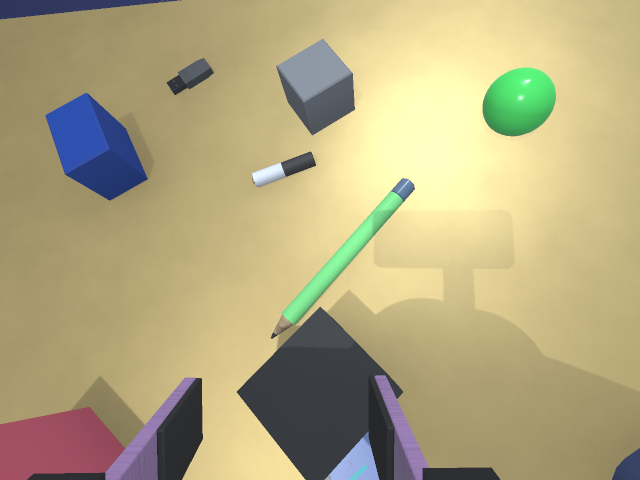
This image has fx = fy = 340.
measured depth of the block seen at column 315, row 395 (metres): 0.14
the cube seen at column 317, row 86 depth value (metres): 0.219
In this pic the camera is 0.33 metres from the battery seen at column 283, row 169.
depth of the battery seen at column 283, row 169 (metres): 0.33
